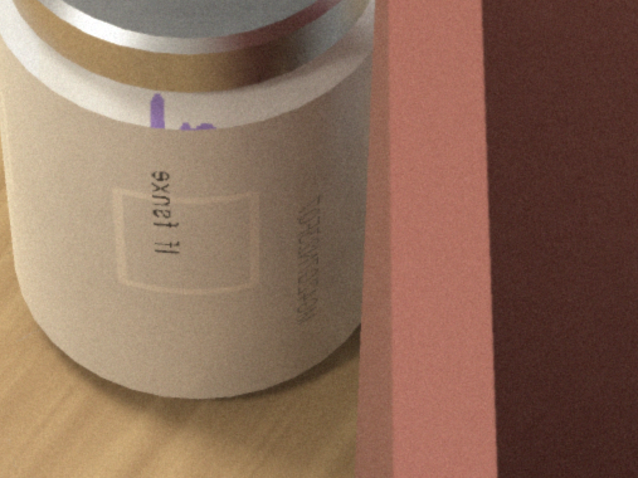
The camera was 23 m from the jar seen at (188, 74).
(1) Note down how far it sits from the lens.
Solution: About 22.8 inches, going by the photo. Is 23 m a typo?
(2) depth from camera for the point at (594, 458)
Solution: I'd estimate 23.8 inches.
